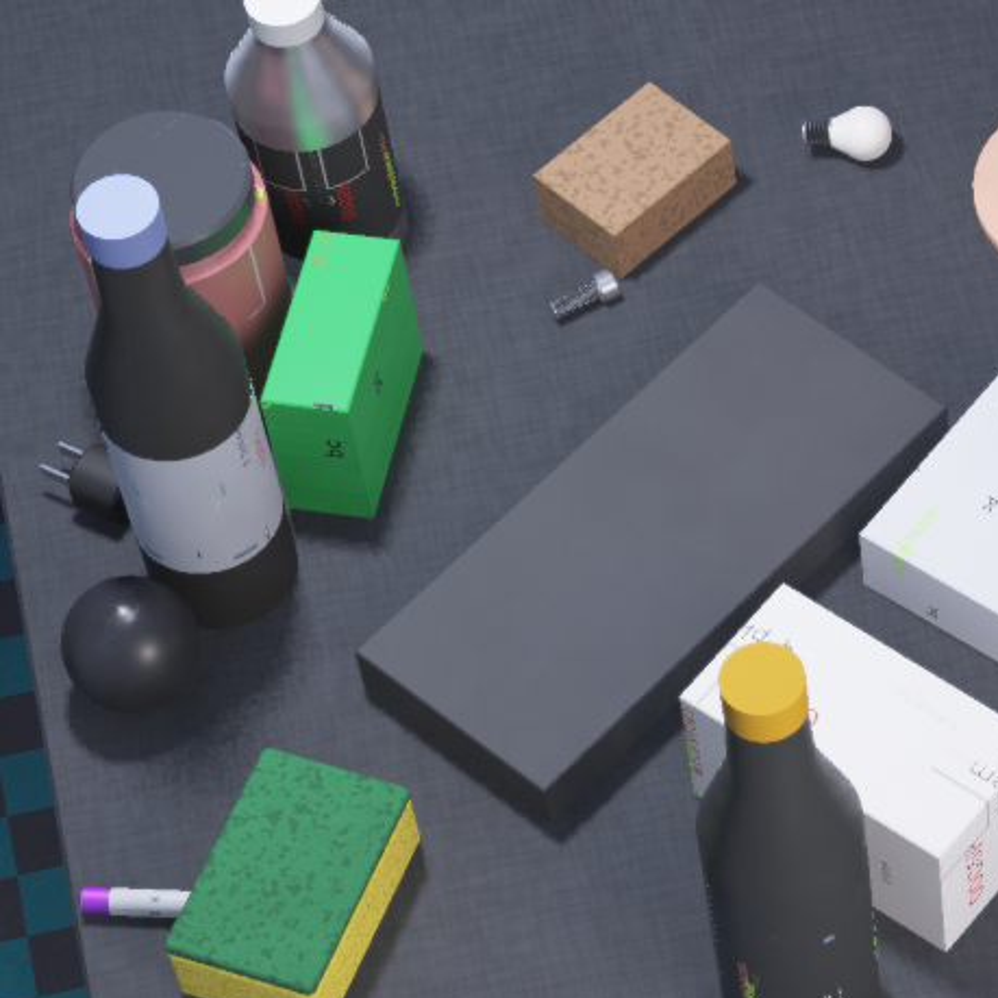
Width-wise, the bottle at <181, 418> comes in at 0.06 m.
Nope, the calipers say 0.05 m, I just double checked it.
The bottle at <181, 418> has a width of 0.05 m.
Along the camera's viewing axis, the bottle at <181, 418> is 1.49 m out.
